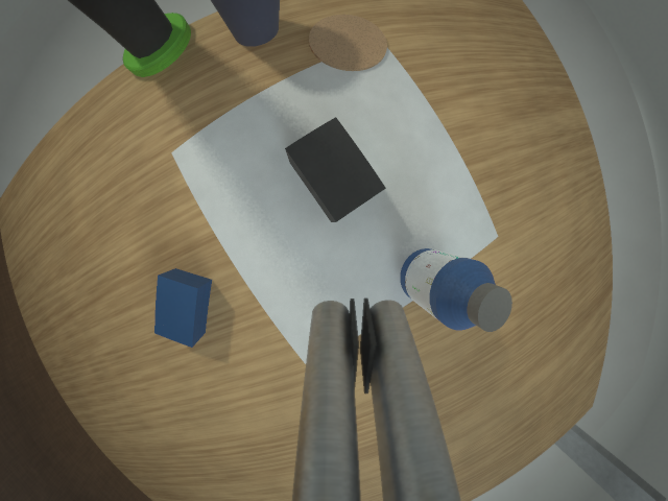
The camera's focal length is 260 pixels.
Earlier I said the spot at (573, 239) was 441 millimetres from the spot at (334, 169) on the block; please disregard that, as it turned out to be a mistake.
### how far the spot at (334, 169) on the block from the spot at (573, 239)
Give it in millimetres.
374 millimetres

